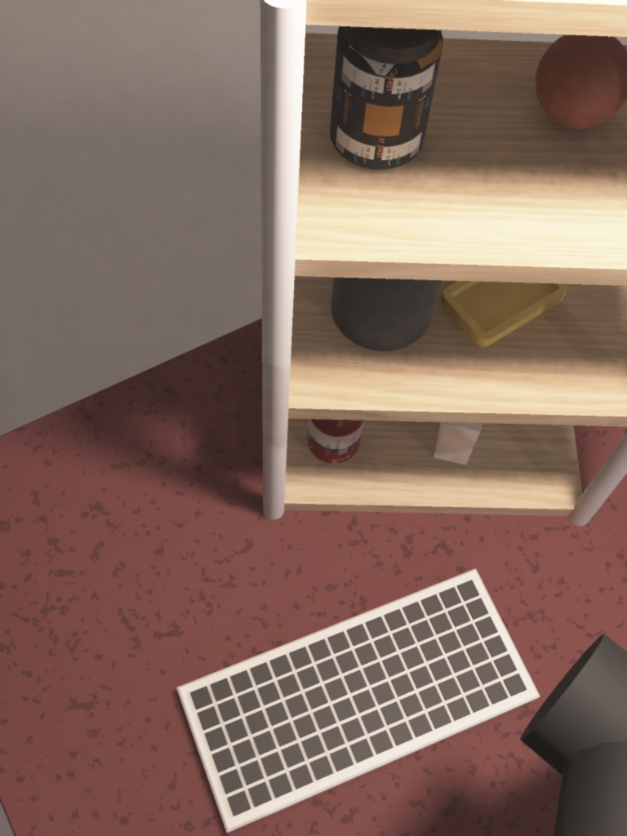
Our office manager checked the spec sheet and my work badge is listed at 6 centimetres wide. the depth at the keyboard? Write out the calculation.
Actual size ~ 12.9 cm
Endpoints: (325, 629), (383, 765)
Size in the image = sqrt((383 - 325)**2 + (765 - 629)**2) = 148 px
Focal length ~ 1000 px
Depth = focal length * actual size / size in the image = 1000 * 12.9 / 148 = 87.2 cm
